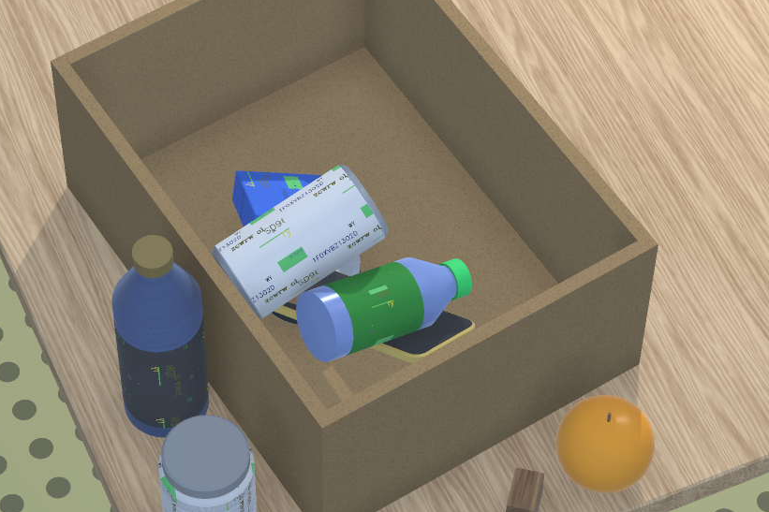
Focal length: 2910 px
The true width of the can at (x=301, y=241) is 0.06 metres.
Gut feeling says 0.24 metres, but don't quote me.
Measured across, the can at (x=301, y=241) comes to 0.06 metres.
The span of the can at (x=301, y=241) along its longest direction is 0.12 metres.
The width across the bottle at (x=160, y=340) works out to 0.07 metres.
